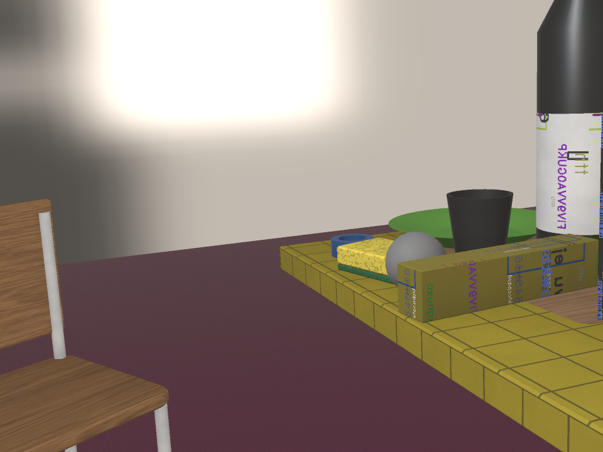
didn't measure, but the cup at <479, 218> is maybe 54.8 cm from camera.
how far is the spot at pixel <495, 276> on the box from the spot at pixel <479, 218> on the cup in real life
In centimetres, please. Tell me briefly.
Approximately 11.8 cm.

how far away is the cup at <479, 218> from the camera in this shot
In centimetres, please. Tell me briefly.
Roughly 75.8 cm.

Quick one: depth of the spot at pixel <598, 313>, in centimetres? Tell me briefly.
Approximately 61.1 cm.

